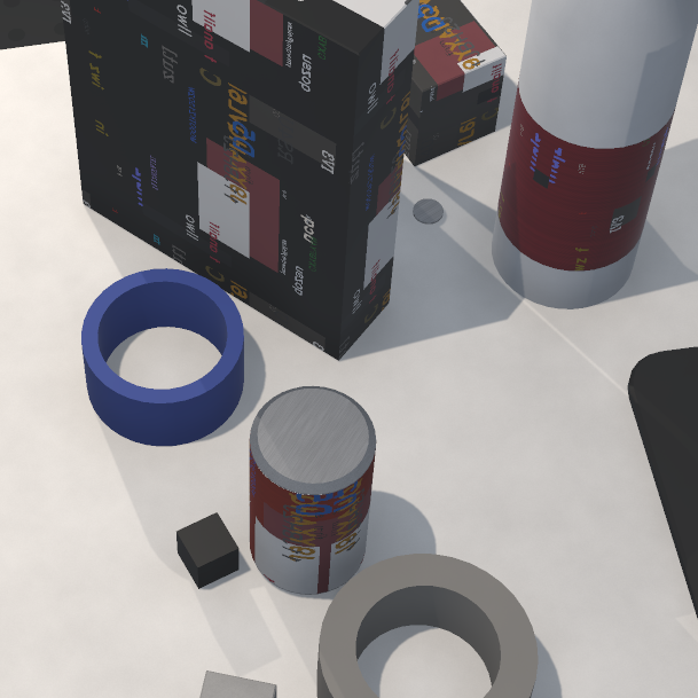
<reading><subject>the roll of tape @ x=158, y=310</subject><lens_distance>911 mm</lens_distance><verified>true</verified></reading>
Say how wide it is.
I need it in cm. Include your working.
Depth ≈ 91.1 cm (as stated)
Endpoints: (84, 357), (243, 357)
Apparent span = 243 - 84 = 159 px
Focal length ≈ 2040 px
Real span = depth * apparent span / focal length = 91.1 * 159 / 2040 = 7.1 cm
